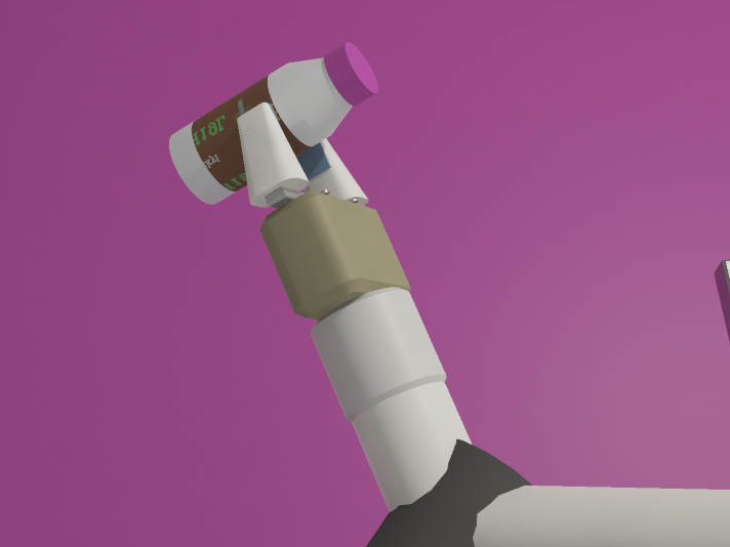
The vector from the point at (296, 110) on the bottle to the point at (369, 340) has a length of 125 mm.
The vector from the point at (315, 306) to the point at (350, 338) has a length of 23 mm.
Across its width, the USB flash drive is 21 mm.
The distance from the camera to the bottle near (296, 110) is 779 mm.
